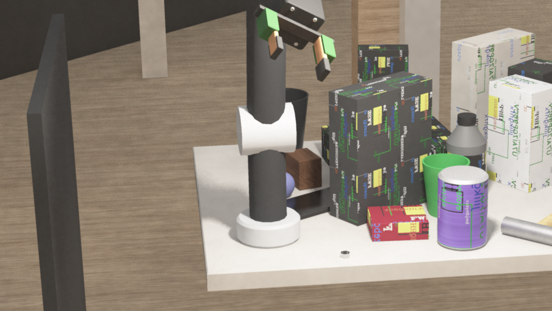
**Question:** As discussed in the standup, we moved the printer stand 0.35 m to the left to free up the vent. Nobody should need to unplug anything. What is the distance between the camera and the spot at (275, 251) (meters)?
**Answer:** around 2.05 m

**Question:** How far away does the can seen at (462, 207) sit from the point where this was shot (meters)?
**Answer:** around 2.01 m

